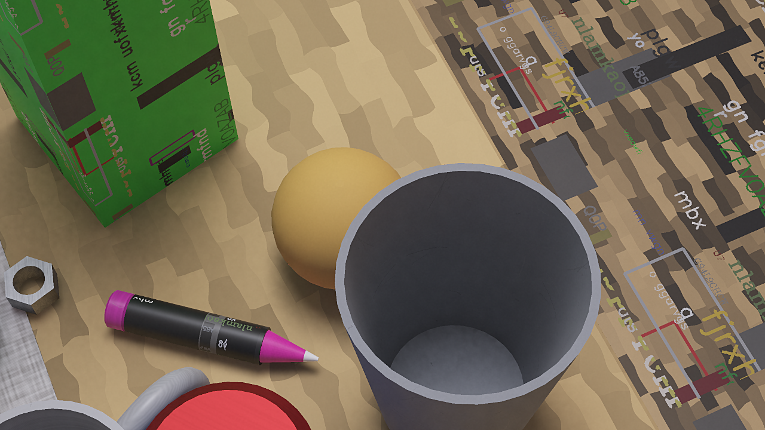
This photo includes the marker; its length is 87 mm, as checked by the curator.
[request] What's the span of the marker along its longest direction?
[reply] 87 mm
